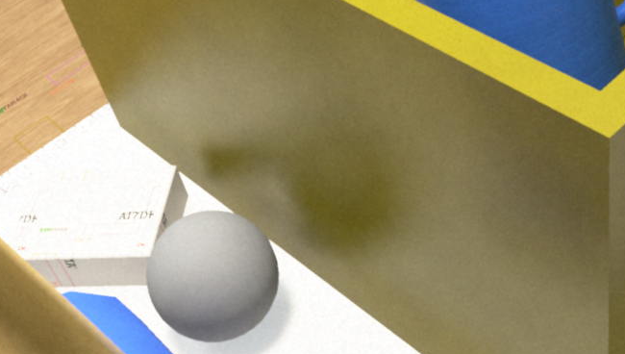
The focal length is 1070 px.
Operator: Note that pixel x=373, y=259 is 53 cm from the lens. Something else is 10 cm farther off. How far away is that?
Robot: 63 cm
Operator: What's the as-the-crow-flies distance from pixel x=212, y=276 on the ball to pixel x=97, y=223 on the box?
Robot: around 12.1 cm
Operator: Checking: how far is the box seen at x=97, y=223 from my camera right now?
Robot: around 63.6 cm
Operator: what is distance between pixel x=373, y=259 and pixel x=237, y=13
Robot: around 14.1 cm
